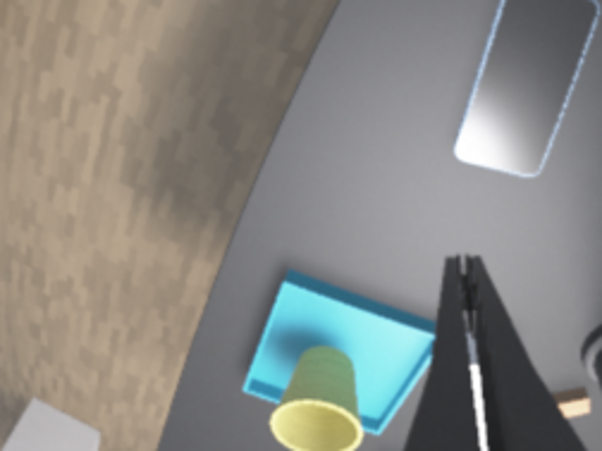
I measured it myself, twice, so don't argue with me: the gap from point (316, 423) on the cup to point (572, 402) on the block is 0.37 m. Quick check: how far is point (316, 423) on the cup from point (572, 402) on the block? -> 0.37 m.
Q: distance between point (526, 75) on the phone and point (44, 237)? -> Approximately 1.93 m.
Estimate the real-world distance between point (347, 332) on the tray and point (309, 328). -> Approximately 0.051 m.
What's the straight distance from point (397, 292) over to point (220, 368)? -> Approximately 0.305 m.
